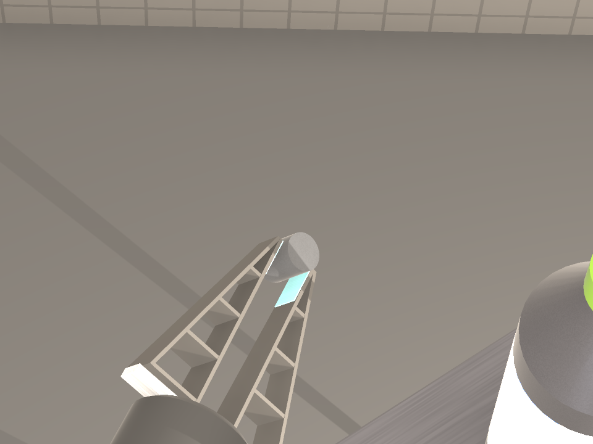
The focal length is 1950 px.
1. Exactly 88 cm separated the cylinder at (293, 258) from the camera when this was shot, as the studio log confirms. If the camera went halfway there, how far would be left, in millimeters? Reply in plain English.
It works out to 440 millimeters.
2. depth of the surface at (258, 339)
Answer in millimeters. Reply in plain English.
The depth is 880 millimeters.
